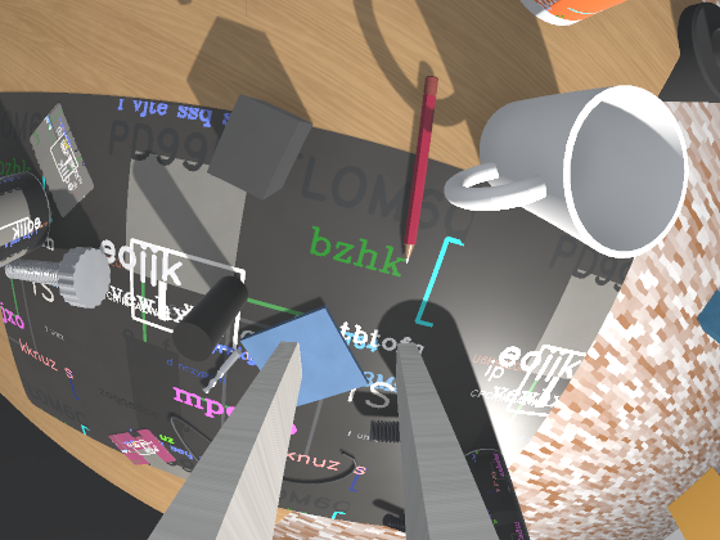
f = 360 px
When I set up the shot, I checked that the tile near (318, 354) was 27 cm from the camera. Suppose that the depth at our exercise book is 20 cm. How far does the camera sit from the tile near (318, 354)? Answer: 27 cm
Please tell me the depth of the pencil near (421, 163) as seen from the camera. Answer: 21.4 cm
